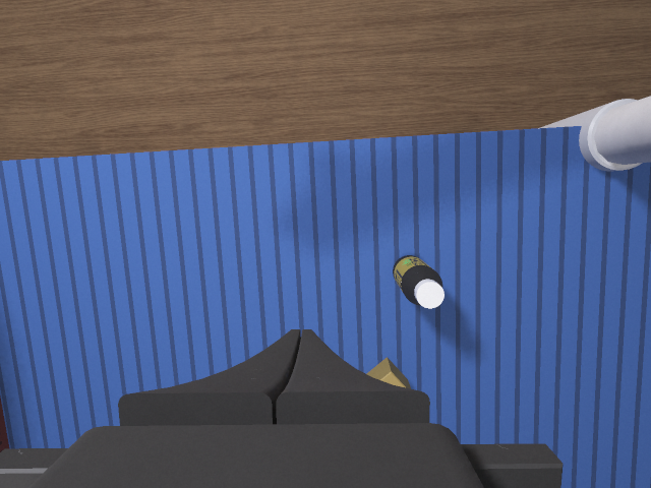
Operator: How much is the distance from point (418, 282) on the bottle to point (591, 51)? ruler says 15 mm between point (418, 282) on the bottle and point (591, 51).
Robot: It looks closer to 1388 mm, so I'd double-check that 15 mm.
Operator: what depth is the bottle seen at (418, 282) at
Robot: about 407 mm
